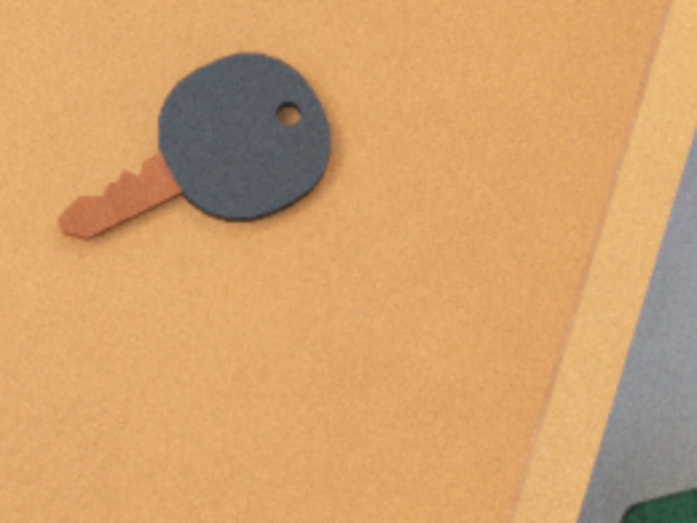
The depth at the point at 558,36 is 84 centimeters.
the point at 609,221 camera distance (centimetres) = 62
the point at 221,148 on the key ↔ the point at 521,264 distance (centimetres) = 6.2
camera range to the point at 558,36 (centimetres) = 84
